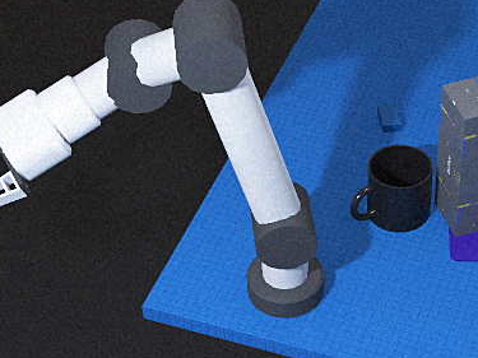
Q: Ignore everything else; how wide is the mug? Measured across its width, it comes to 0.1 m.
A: 0.1 m
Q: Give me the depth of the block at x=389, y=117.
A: ~2.22 m
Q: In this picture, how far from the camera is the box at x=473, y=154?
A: ~1.94 m
